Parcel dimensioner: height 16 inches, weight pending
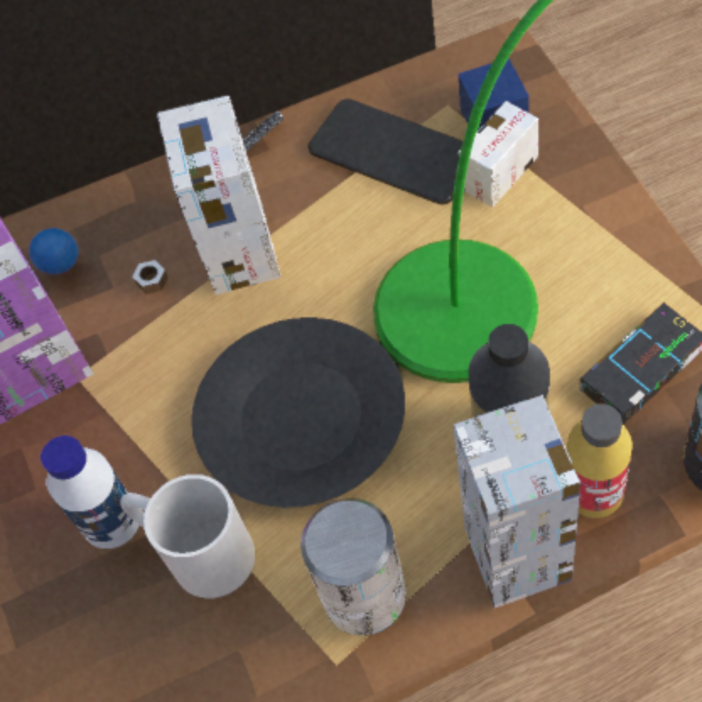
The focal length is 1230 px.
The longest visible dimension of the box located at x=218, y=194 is 7 inches.
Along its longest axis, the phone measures 6 inches.
